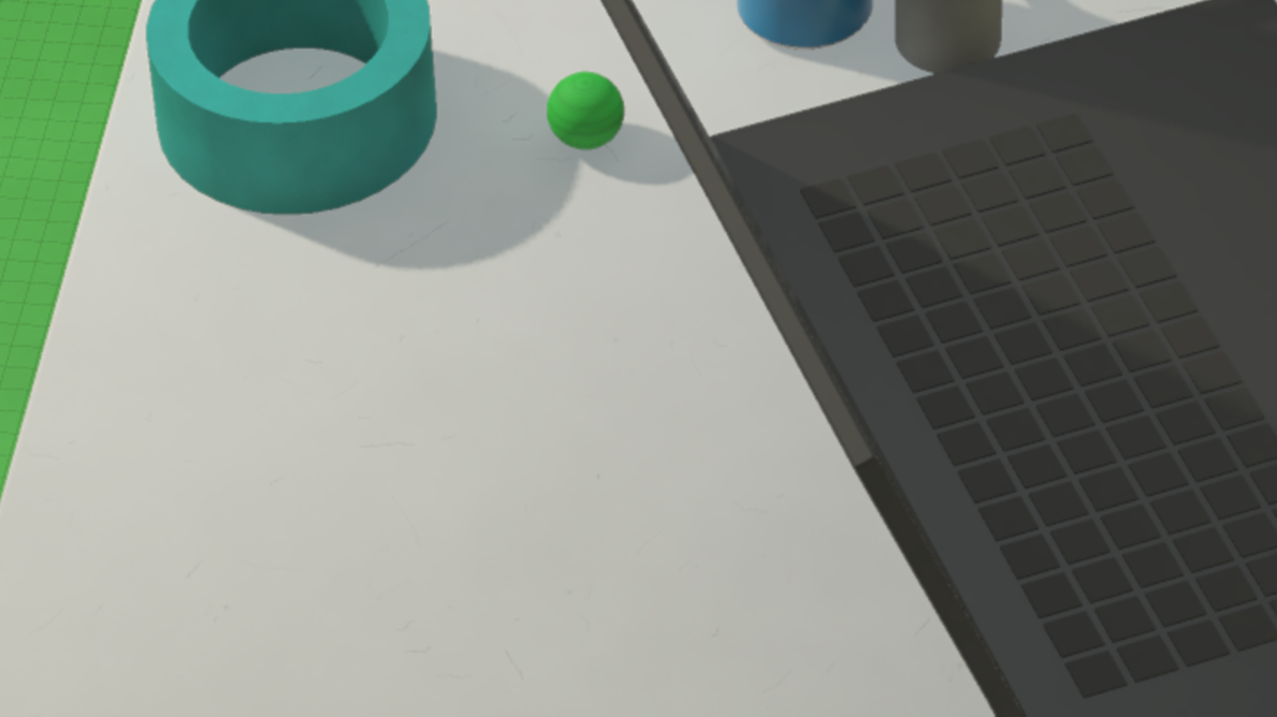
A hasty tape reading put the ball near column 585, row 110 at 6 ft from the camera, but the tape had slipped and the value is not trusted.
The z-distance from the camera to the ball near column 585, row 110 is 7 ft.
